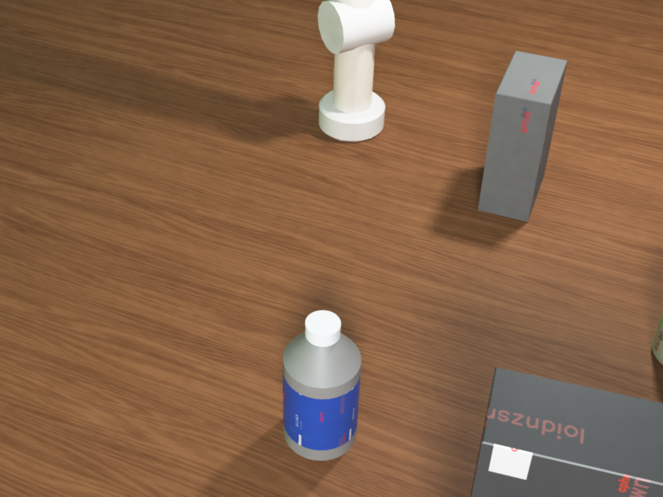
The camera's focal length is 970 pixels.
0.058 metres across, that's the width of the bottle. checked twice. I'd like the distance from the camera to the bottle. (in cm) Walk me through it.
Actual size ≈ 5.8 cm (your figure)
Edges: (283, 385), (359, 385)
Size in the image = 359 - 283 = 76 px
Depth = focal length * actual size / size in the image = 970 * 5.8 / 76 = 74.0 cm
